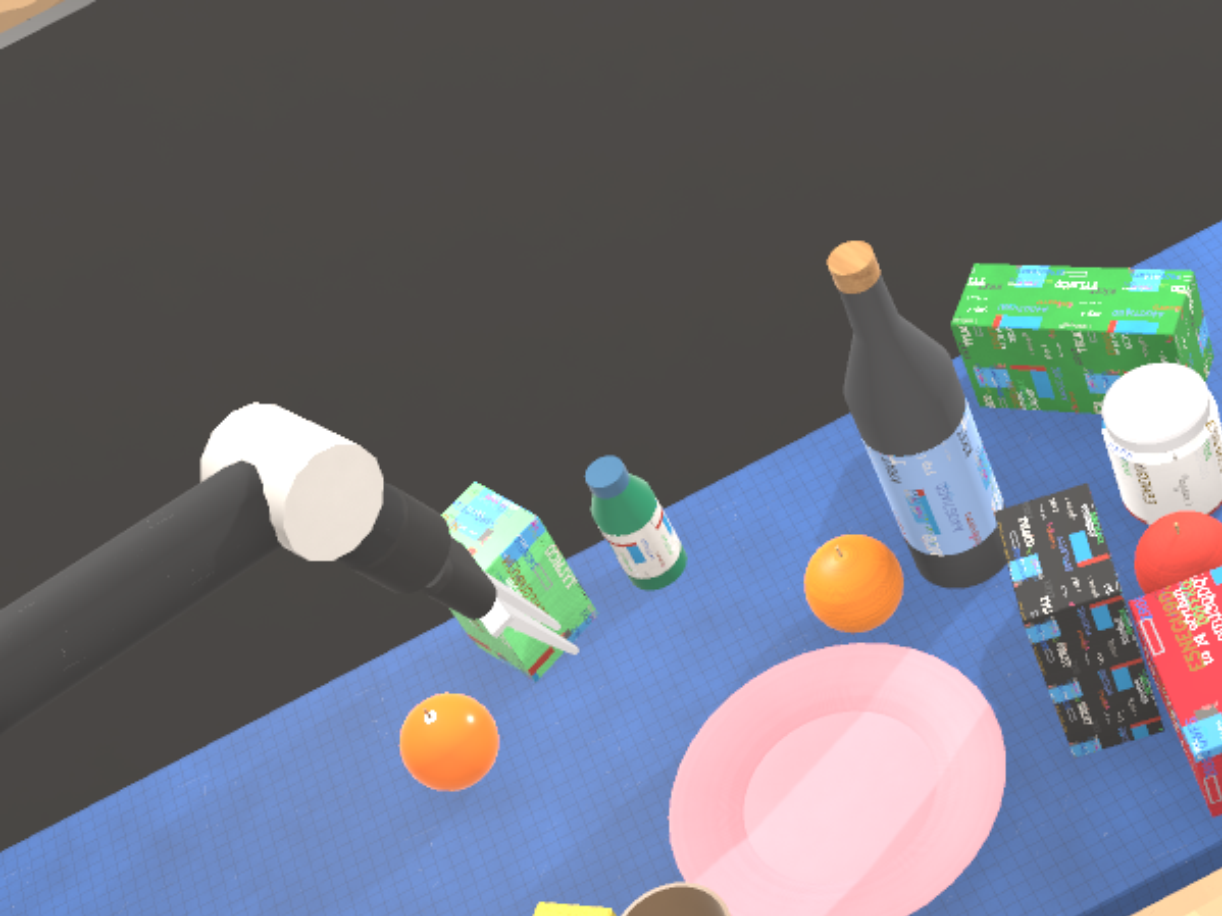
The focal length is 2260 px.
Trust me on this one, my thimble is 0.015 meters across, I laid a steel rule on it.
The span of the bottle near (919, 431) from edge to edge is 0.07 meters.
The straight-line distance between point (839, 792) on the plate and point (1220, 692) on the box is 0.28 meters.
